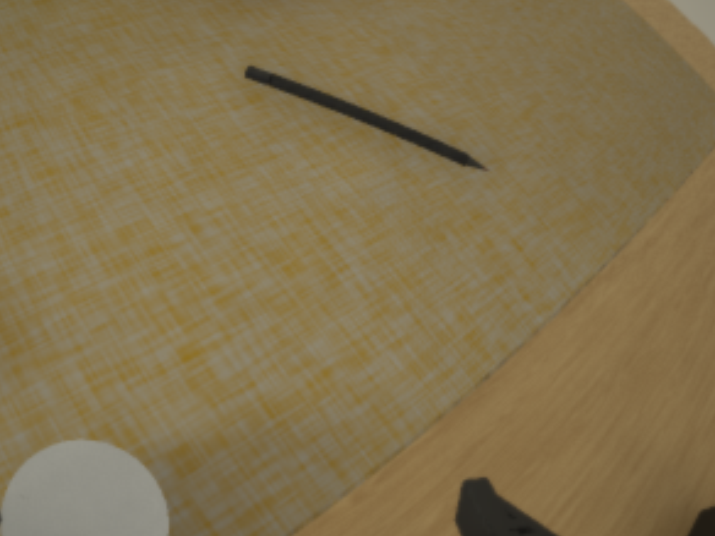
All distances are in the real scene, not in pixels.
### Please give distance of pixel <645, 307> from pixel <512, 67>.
1.125 metres.

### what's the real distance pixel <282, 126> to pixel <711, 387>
1.437 metres.

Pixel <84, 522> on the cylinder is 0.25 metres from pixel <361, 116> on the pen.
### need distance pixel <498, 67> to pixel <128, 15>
0.272 metres.

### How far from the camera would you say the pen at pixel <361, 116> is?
0.317 metres.

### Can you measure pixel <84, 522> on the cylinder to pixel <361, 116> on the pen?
0.25 metres.

